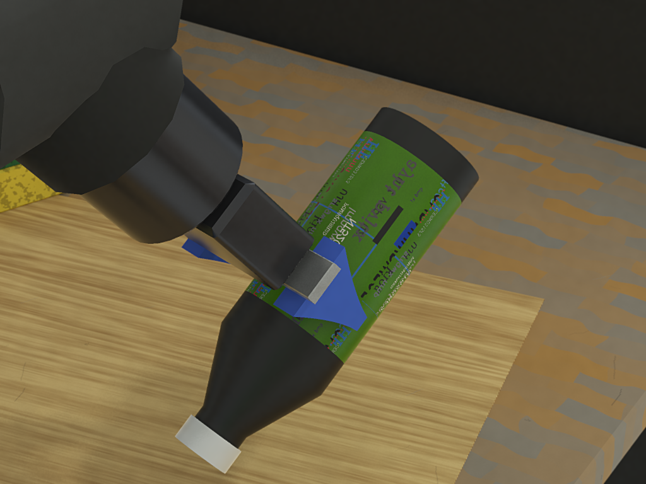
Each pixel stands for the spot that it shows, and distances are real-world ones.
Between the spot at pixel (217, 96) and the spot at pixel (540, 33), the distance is 24.8 cm.
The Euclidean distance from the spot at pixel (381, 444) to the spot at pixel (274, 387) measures 12.5 cm.
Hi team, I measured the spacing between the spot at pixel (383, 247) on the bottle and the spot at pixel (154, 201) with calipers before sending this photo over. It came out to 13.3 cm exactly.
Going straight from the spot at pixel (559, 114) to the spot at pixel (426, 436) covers 39.8 cm.
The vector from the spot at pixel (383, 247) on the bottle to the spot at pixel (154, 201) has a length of 13.3 cm.
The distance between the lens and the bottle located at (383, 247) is 73.9 cm.
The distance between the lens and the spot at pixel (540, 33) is 114.3 cm.
